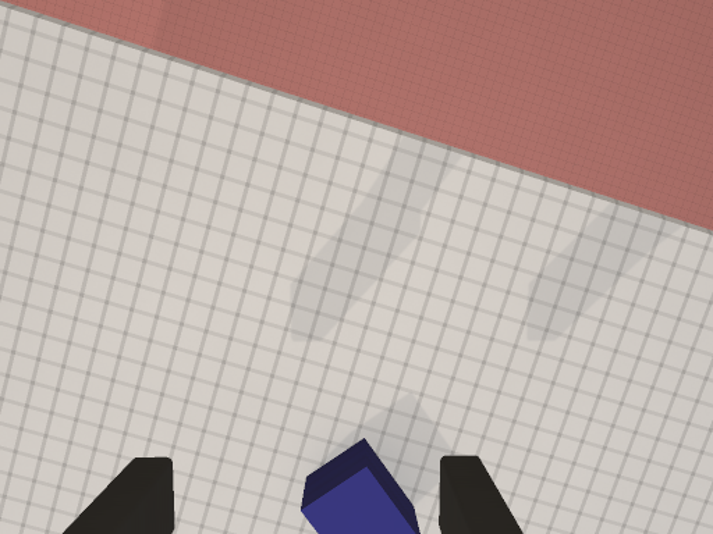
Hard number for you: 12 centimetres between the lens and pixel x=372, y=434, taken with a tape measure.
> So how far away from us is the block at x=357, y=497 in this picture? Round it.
The block at x=357, y=497 is at a depth of 11 centimetres.
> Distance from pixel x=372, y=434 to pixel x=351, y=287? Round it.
From pixel x=351, y=287 to pixel x=372, y=434 it is 4 centimetres.
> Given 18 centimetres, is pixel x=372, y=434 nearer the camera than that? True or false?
True
